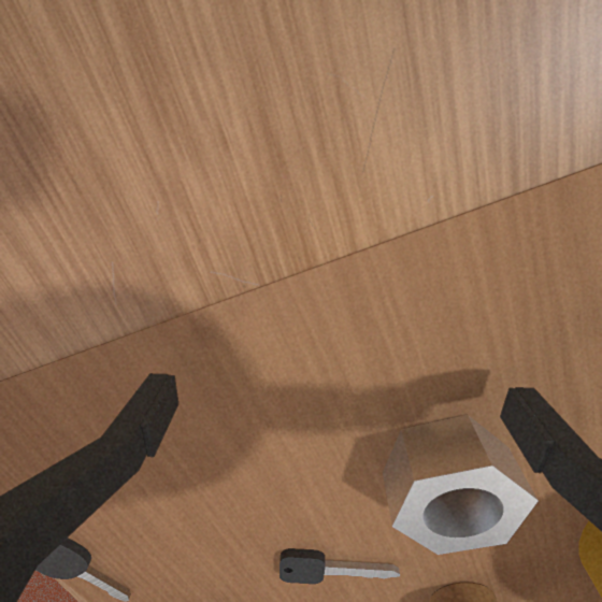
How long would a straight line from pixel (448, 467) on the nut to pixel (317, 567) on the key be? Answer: 90 mm
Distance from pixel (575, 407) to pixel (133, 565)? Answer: 192 mm
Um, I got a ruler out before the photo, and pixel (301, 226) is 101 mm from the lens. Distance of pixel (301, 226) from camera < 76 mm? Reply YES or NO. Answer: NO
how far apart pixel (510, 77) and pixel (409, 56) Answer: 23 mm
